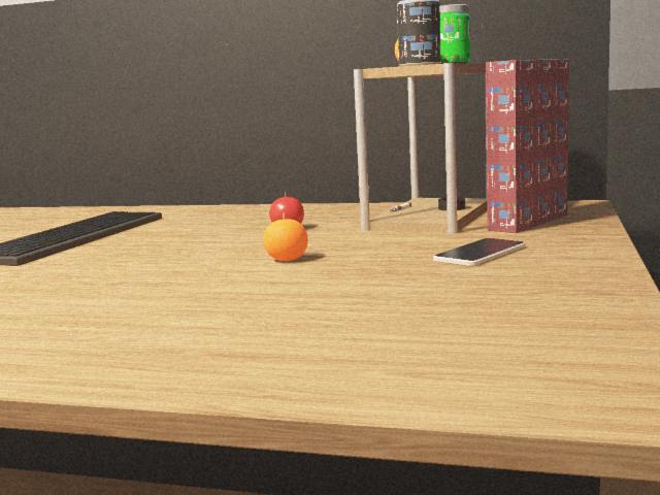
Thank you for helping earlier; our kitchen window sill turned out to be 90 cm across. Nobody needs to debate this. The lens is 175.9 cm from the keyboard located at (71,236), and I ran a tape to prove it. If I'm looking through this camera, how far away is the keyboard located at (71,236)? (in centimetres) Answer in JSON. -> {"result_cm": 175.9}
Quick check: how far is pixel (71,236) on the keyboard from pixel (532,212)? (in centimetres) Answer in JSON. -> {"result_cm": 106.8}
